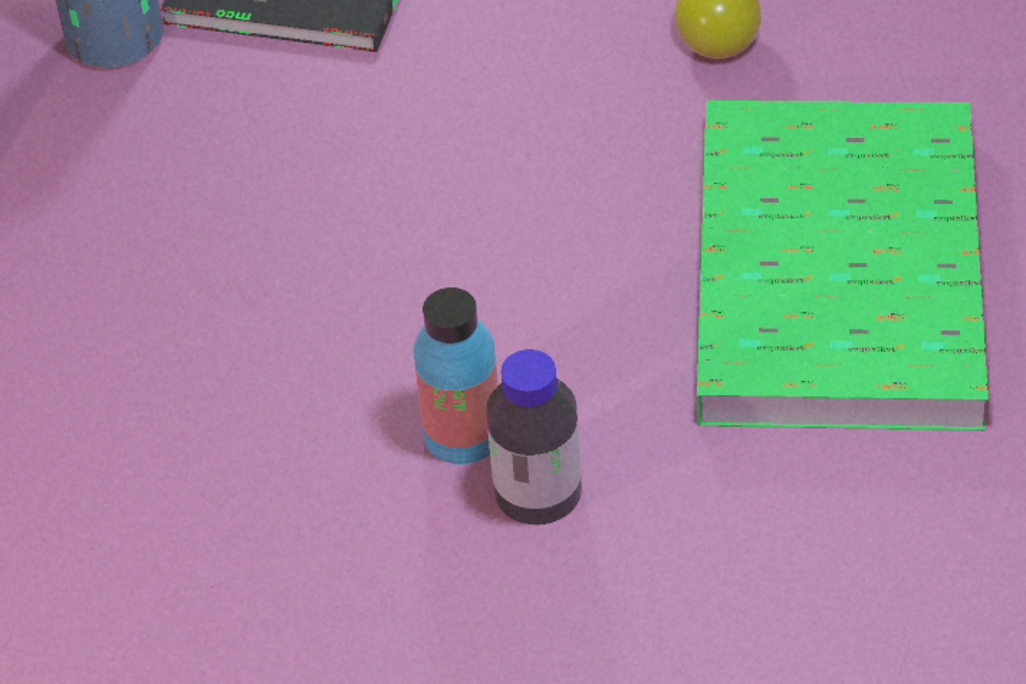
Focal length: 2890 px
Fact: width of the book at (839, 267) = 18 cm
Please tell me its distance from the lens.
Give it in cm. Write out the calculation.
Real size = 18.0 cm, as given
Edges: (701, 264), (978, 266)
Size in pixels = sqrt((978 - 701)**2 + (266 - 264)**2) = 277 px
Distance = focal length * real size / size in pixels = 2890 * 18.0 / 277 = 187.8 cm
